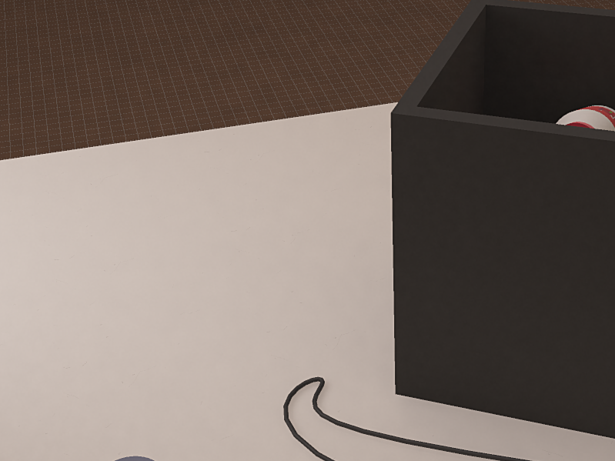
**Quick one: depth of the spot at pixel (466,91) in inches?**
34 in

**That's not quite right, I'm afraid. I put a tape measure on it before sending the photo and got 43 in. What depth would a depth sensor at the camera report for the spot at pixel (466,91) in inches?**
43 in

